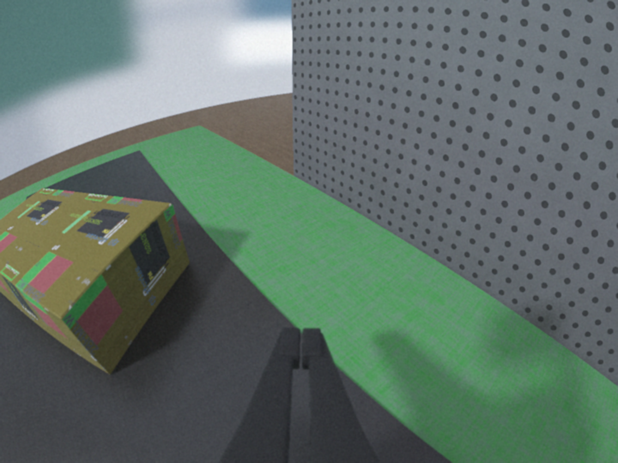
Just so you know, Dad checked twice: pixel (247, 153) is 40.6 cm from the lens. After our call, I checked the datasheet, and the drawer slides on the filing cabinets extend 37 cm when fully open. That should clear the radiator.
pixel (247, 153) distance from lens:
40.6 cm.
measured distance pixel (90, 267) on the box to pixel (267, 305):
11.1 cm.
